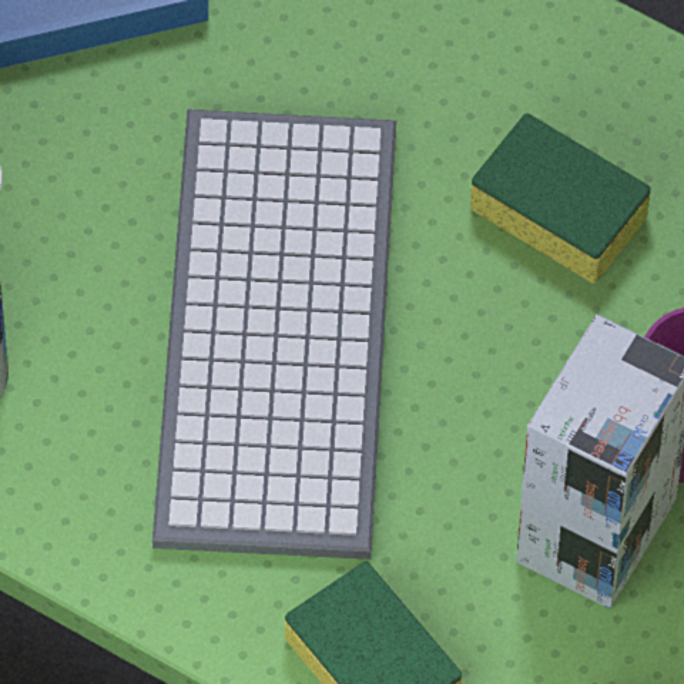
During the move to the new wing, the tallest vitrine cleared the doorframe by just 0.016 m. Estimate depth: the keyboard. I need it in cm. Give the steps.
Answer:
True size ≈ 12.8 cm
Endpoints: (170, 328), (382, 340)
Size in the image = √((382 − 170)² + (340 − 328)²) = 212 px
Focal length ≈ 5420 px
Distance from the camera = focal length × true size / size in the image = 5420 × 12.8 / 212 = 327.2 cm
